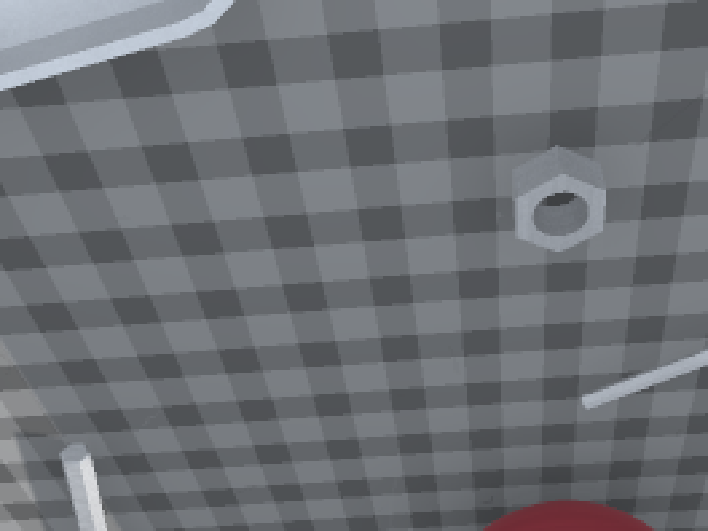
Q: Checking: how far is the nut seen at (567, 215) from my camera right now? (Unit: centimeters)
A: about 21.5 cm
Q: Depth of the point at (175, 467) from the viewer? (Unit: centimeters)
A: about 29.2 cm
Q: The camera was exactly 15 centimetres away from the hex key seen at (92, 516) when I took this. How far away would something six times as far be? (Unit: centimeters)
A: 90 cm
